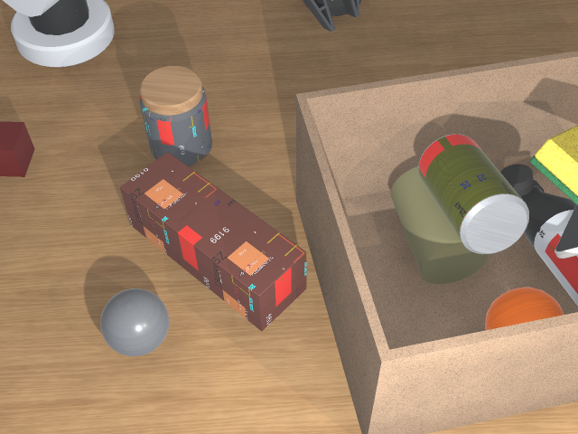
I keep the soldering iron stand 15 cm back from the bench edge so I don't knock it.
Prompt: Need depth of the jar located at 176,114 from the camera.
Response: 83.3 cm

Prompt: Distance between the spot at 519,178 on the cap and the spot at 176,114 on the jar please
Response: 38.7 cm

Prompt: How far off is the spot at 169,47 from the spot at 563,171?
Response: 60.2 cm

